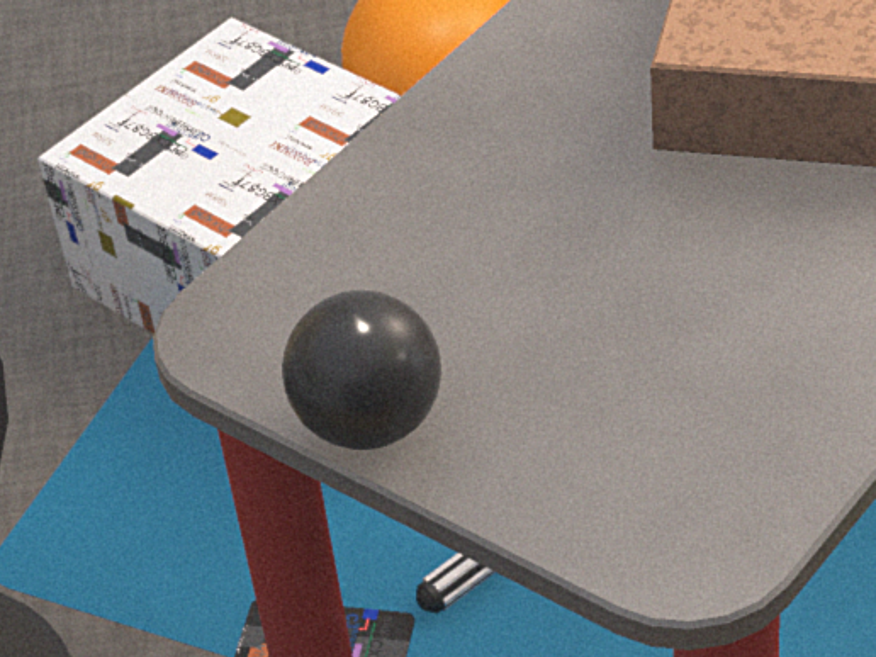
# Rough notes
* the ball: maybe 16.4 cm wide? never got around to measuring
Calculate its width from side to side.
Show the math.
Depth ≈ 43.8 cm
Endpoints: (282, 370), (440, 370)
Size in the image = 440 - 282 = 158 px
Focal length ≈ 2310 px
Real size = depth · size in the image / focal length = 43.8 · 158 / 2310 = 3.0 cm
